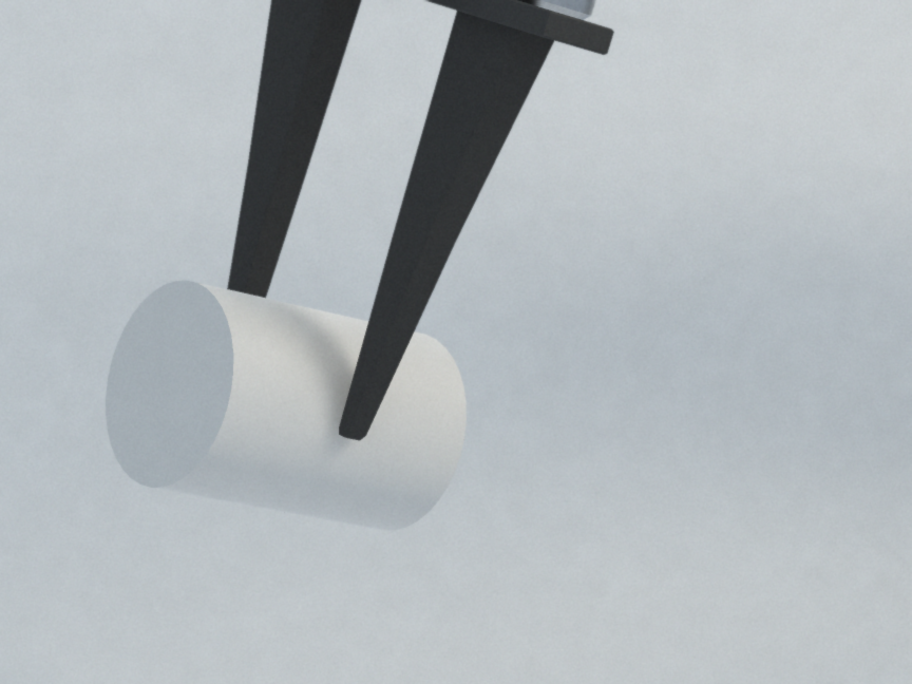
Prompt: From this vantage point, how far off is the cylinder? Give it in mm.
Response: 873 millimetres

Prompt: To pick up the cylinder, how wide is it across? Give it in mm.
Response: 47 millimetres

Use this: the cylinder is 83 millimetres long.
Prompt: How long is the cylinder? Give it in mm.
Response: 83 millimetres

